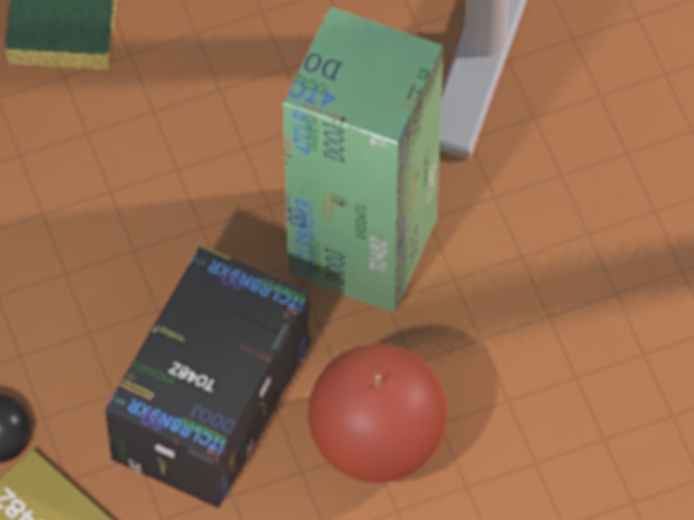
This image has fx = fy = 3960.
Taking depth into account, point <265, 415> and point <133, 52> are 0.27 m apart.
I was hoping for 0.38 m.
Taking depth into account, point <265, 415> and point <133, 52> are 0.27 m apart.
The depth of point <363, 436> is 2.3 m.
